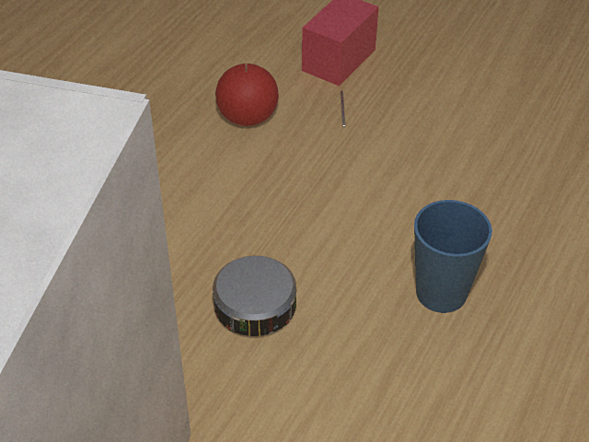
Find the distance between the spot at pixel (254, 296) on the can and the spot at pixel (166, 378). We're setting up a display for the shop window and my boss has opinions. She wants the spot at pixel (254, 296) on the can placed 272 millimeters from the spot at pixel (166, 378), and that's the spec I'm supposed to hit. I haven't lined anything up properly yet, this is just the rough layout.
211 millimeters.
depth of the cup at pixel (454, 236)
1030 millimeters.
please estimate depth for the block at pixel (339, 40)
1243 millimeters.
